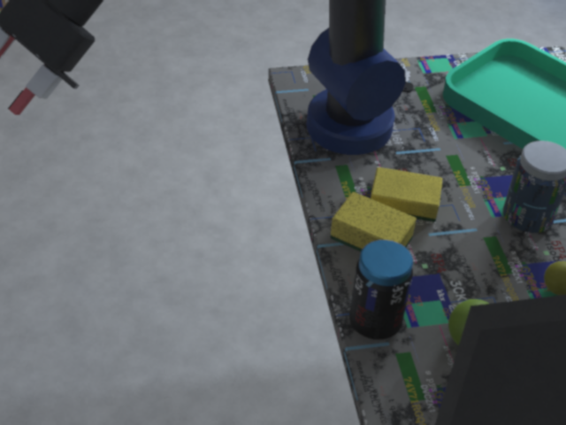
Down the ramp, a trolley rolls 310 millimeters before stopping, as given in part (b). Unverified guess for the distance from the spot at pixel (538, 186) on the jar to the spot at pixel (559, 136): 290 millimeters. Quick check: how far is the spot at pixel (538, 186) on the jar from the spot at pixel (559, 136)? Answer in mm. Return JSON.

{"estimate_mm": 239}

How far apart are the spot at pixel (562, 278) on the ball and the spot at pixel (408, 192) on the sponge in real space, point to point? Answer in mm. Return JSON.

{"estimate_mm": 229}

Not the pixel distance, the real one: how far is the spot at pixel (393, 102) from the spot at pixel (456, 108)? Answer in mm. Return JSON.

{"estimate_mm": 160}

